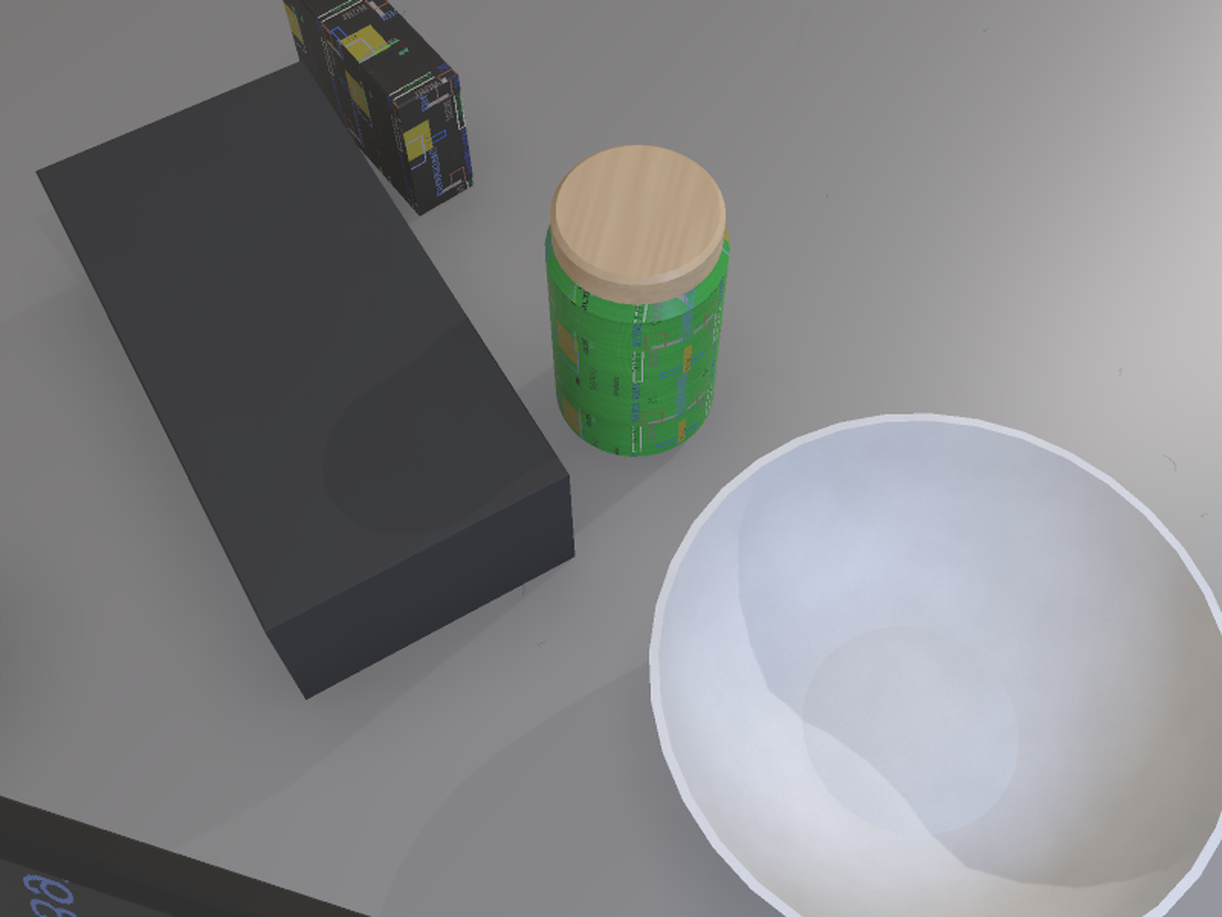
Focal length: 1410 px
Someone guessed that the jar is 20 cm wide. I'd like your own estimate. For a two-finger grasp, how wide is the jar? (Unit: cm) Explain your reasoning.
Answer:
Distance ~ 48.2 cm
Edge pixels: (549, 301), (723, 301)
Size in the image = 723 - 549 = 174 px
Physical size = distance * size in the image / focal length = 48.2 * 174 / 1410 = 5.9 cm
